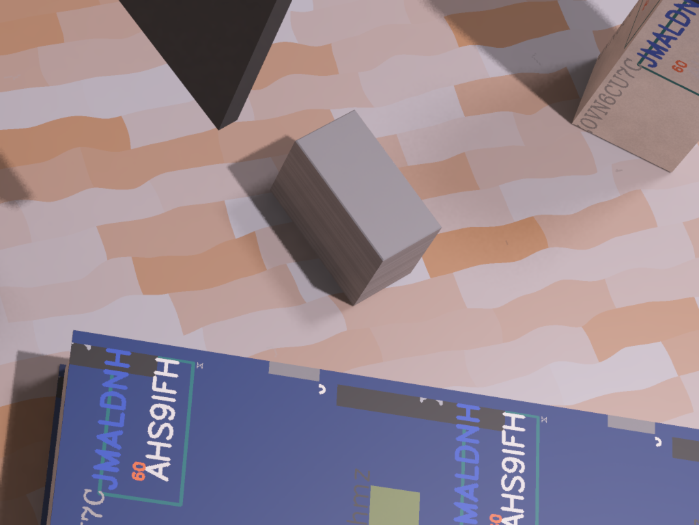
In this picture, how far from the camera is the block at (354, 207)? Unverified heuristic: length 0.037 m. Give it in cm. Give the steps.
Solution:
Actual size ≈ 6.8 cm
Edge pixels: (303, 136), (404, 276)
Apparent size = √((404 − 303)² + (276 − 136)²) = 173 px
Focal length ≈ 2160 px
Distance = focal length × actual size ÷ apparent size = 2160 × 6.8 ÷ 173 = 84.9 cm
